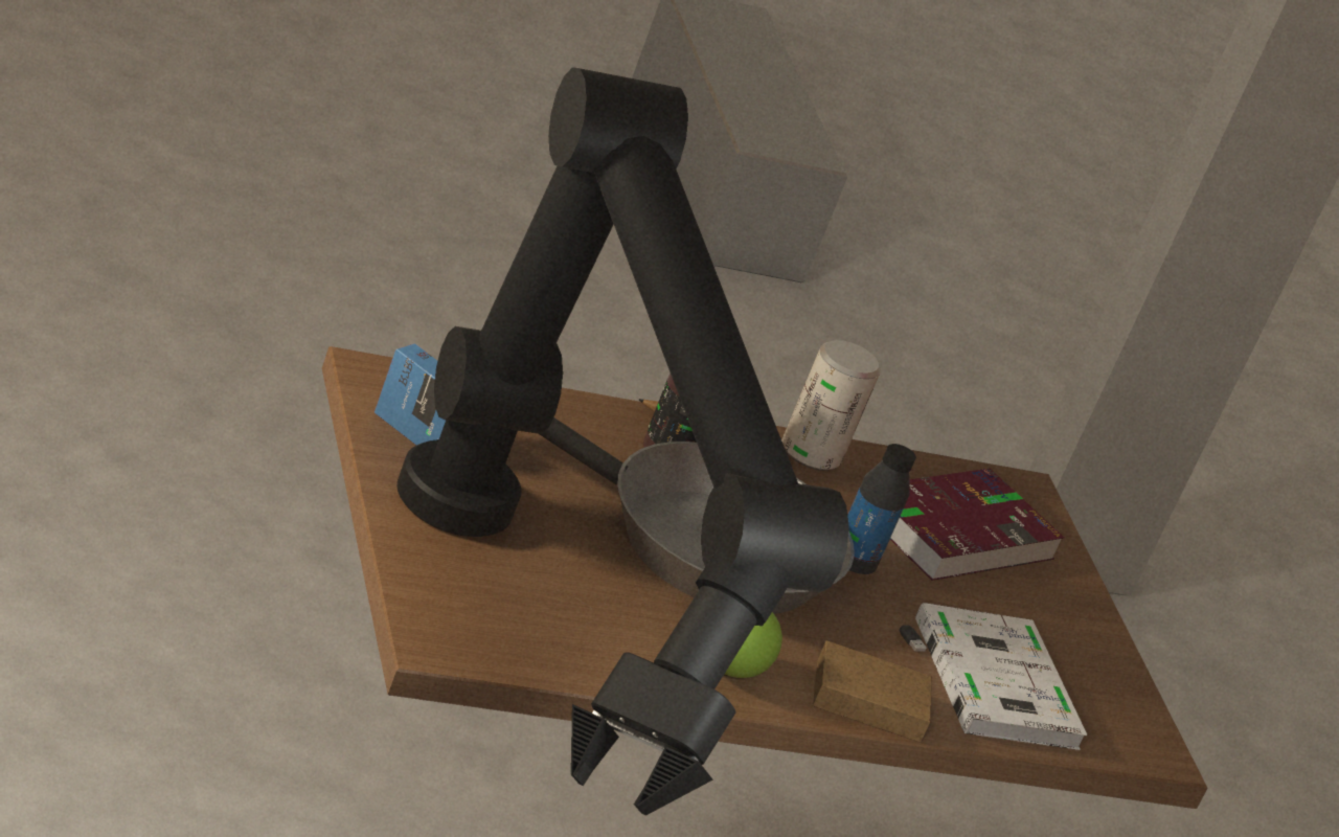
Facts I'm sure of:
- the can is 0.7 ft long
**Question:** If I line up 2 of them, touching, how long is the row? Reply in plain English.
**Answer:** That would be 1.4 ft.

